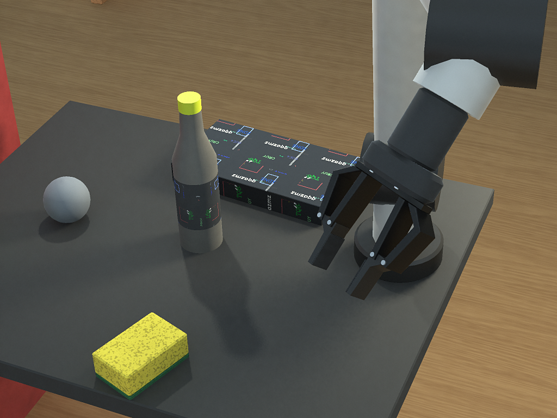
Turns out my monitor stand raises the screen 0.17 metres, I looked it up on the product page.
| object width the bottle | 0.06 metres |
